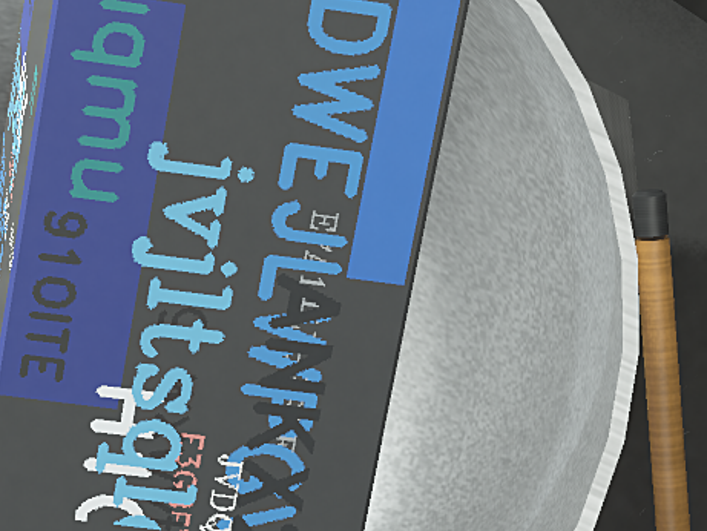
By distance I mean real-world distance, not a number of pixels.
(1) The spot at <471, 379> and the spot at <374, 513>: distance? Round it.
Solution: 0.03 meters.
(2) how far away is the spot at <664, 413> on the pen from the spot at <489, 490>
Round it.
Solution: 0.08 meters.
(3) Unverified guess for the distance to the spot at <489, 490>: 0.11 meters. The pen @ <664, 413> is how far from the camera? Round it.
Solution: 0.82 meters.
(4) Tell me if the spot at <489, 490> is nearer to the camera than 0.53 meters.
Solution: No.
